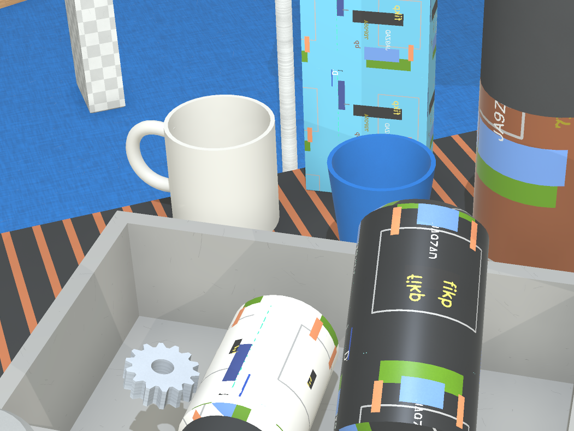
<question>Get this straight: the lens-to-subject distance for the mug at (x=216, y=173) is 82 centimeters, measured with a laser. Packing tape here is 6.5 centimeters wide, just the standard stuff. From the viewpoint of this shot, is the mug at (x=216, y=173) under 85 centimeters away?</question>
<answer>yes</answer>
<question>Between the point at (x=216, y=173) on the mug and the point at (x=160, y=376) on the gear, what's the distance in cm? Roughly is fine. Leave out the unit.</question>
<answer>20</answer>
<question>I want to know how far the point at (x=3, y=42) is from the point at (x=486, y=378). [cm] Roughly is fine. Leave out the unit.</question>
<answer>224</answer>
